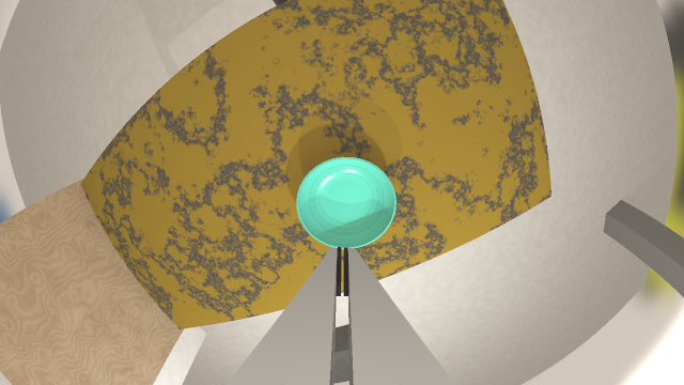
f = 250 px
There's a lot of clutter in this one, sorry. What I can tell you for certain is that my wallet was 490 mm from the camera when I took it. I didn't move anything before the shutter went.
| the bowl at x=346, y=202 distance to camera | 392 mm |
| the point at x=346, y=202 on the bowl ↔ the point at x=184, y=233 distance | 337 mm |
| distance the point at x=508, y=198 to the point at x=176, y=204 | 635 mm |
